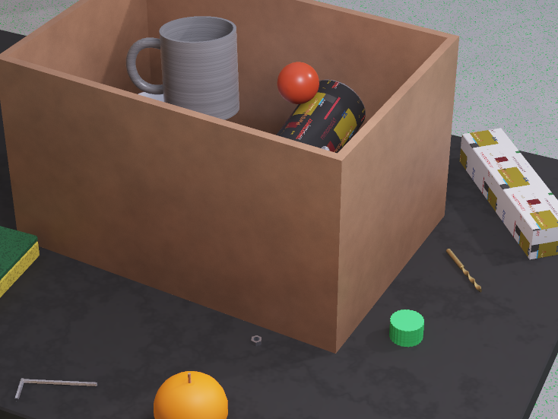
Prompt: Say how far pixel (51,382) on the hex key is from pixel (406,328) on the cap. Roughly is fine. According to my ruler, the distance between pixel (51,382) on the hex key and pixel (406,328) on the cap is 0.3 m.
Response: 0.3 m

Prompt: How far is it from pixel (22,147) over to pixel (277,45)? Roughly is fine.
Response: 0.3 m

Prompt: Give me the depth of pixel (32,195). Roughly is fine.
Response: 1.3 m

